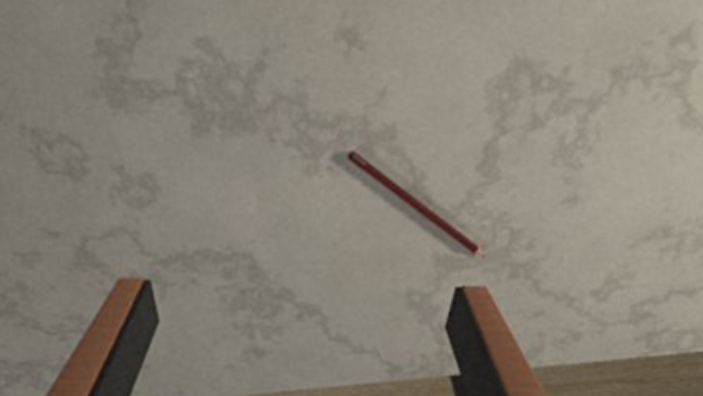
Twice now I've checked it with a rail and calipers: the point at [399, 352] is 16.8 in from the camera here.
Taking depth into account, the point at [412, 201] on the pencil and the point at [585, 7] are 6.6 in apart.
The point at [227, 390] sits 17.8 in from the camera.
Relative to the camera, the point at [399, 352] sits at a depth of 16.8 in.
